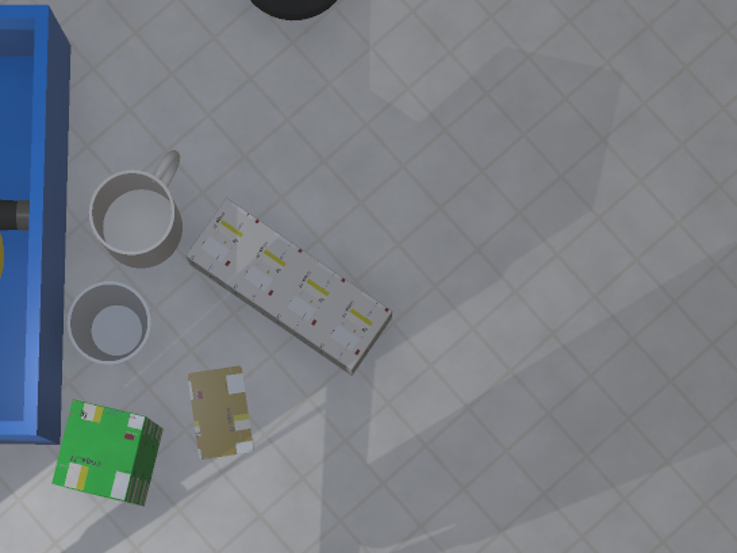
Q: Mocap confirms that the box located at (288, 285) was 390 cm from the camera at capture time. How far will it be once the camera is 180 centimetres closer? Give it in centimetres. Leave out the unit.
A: 210
